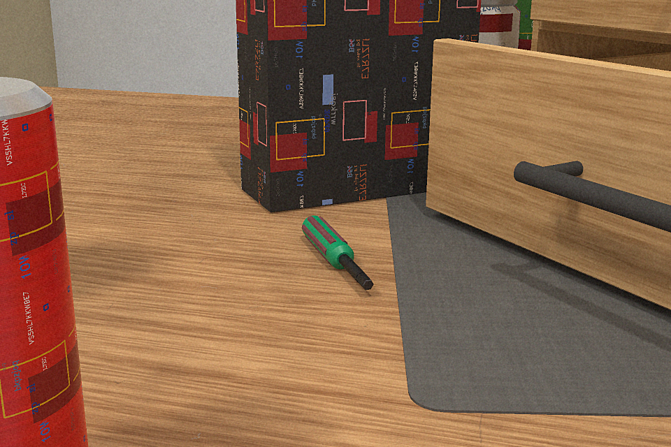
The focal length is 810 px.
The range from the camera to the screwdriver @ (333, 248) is 0.449 metres.
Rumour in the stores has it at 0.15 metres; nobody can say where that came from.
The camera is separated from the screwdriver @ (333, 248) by 0.449 metres.
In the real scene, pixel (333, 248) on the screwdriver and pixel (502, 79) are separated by 0.135 metres, point to point.
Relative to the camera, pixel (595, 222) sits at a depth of 0.419 metres.
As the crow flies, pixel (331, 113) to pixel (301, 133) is 0.025 metres.
